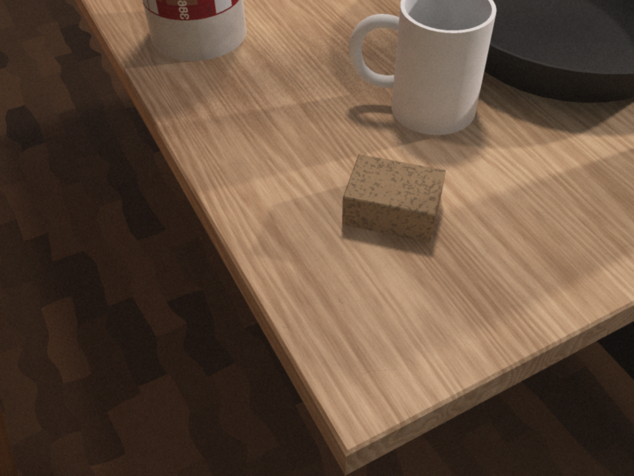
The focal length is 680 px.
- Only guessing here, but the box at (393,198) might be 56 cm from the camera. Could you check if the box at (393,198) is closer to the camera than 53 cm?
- yes
